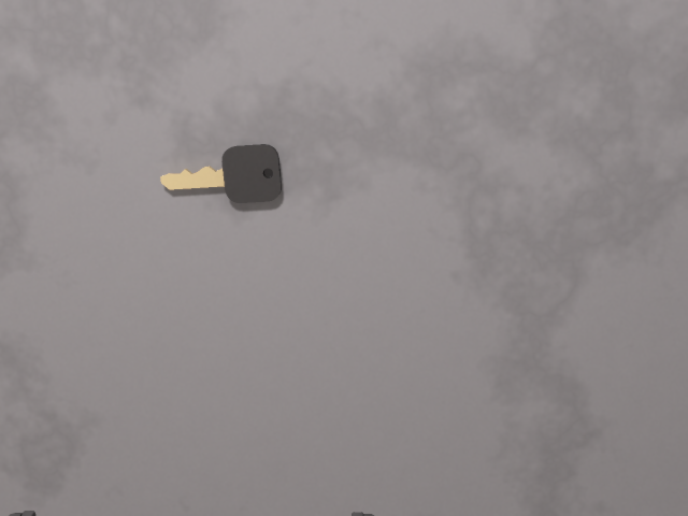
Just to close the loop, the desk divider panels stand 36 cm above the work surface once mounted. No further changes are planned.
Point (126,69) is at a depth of 26.9 cm.
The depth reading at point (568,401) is 29.5 cm.
